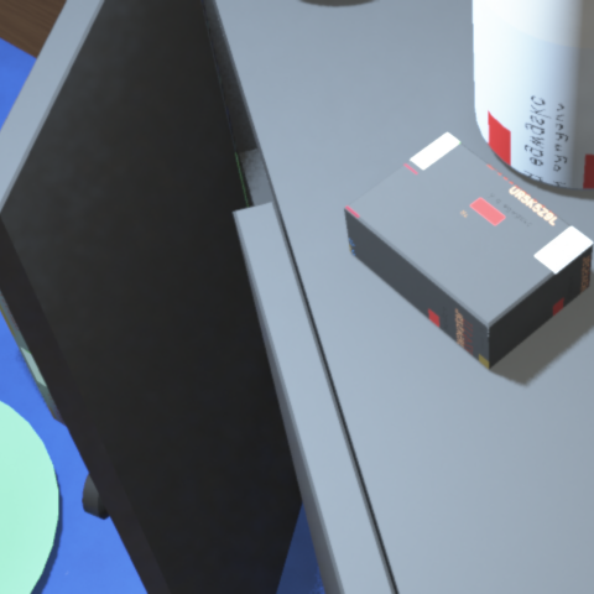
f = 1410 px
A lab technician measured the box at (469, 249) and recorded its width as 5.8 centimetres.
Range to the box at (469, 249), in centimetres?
36.4 centimetres
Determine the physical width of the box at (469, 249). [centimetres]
5.8 centimetres
